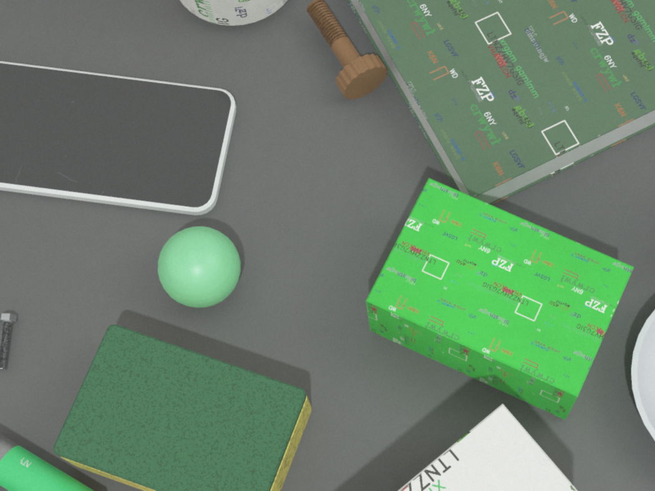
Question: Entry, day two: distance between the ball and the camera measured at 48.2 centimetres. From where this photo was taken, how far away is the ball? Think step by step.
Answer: Distance from the camera = 48.2 cm (as stated)
Answer: 48.2 cm
